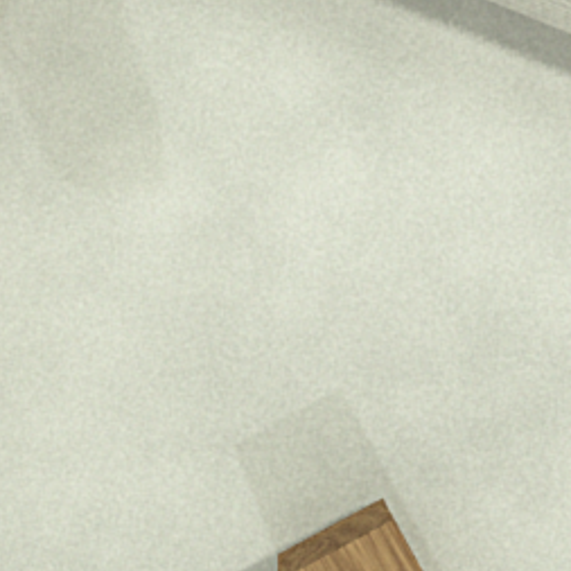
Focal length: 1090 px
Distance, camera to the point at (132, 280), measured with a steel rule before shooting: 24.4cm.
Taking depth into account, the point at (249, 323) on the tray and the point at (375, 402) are 3.4cm apart.
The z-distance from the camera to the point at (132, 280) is 24.4cm.
